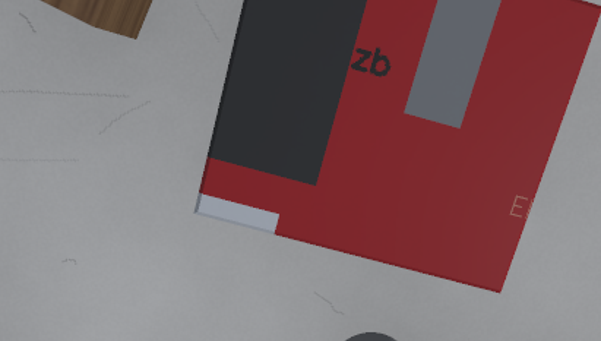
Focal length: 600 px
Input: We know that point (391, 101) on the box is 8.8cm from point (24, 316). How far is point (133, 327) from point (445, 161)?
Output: 7.3cm
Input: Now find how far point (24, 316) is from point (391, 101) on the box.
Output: 8.8cm
